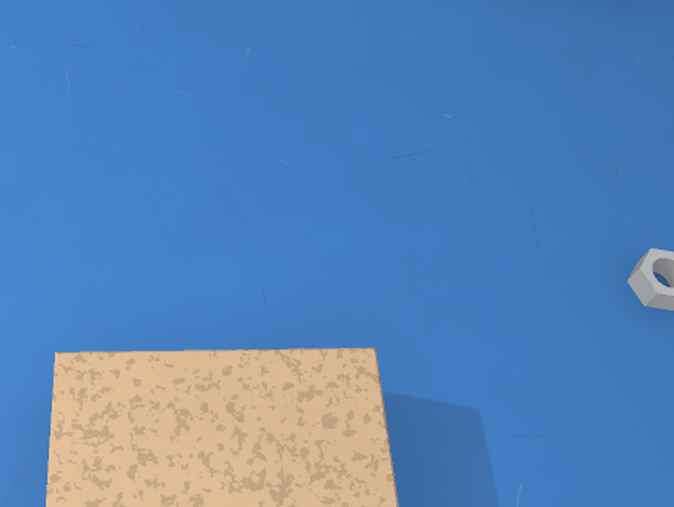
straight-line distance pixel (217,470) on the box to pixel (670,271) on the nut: 19.2 cm
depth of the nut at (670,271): 33 cm
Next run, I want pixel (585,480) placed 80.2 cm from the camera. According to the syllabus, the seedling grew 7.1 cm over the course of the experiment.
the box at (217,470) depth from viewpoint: 23.1 cm
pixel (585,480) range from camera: 28.4 cm
